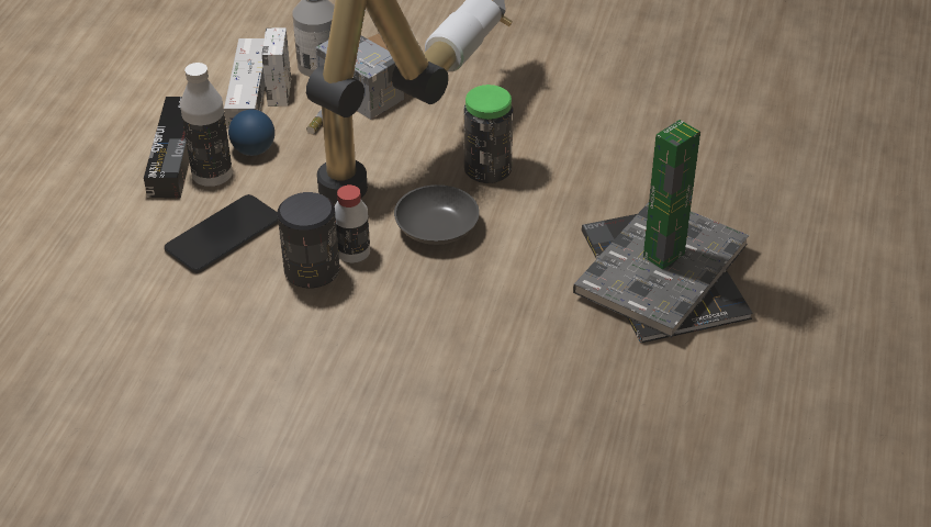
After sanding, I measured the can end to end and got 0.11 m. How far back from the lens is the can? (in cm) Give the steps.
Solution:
Real size ≈ 11.0 cm, as given
Opposite edges: (303, 192), (314, 287)
Size in the image = sqrt((314 - 303)^2 + (287 - 192)^2) = 96 px
Focal length ≈ 1490 px
Distance from the camera = focal length * real size / size in the image = 1490 * 11.0 / 96 = 170.7 cm
